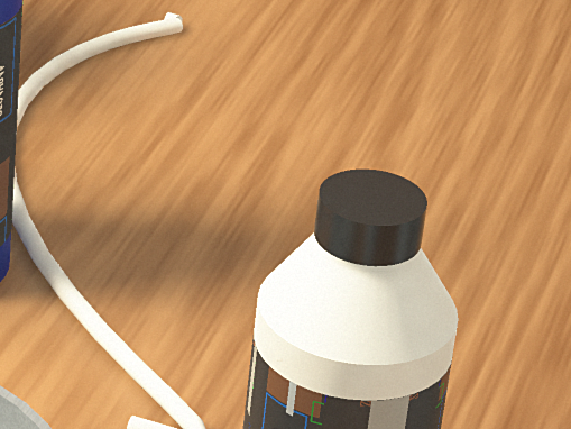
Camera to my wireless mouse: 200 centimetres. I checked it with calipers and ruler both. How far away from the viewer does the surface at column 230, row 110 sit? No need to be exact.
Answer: 97 centimetres
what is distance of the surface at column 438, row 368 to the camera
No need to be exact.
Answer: 70 centimetres
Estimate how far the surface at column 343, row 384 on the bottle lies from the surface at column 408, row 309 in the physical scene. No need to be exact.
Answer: 3 centimetres
